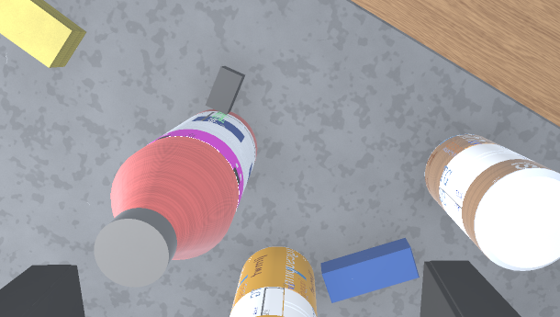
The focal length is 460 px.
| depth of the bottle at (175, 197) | 21.5 cm. |
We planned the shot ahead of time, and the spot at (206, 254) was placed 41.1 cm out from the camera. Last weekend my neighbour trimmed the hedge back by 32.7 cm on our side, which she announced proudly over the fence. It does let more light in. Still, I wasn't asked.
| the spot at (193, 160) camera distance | 23.5 cm. |
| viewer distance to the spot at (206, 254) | 41.1 cm. |
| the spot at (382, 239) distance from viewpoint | 40.1 cm. |
